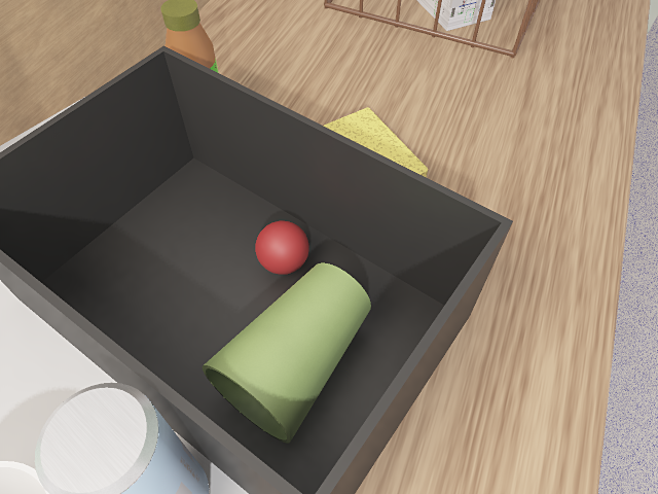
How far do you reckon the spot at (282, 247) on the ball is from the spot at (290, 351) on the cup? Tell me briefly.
Roughly 10.3cm in a straight line.
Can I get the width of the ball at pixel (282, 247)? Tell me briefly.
4.1cm or so.
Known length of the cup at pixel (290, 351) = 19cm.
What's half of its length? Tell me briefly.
It works out to 9.5cm.
